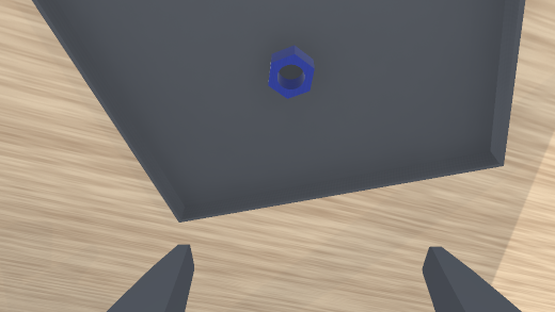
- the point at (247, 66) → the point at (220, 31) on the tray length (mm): 27
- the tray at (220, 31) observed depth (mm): 206
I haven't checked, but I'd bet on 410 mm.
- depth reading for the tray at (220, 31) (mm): 206
